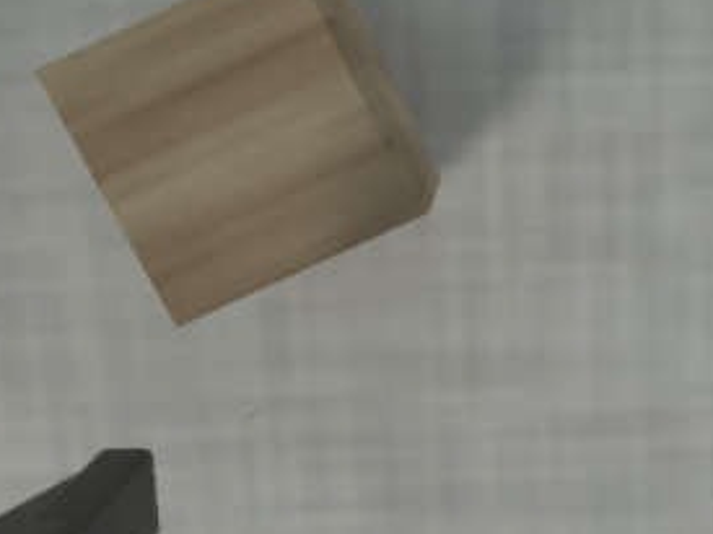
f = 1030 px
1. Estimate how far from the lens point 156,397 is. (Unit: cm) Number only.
21.7
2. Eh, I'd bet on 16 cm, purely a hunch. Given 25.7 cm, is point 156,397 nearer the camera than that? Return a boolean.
True
